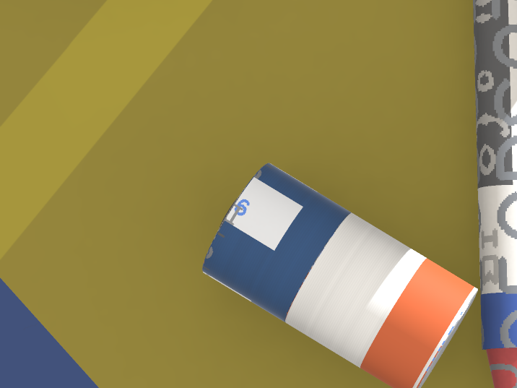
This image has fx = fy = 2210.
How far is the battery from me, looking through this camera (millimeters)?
434
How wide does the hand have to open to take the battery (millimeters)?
25
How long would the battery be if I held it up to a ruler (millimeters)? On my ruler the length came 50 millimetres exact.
50
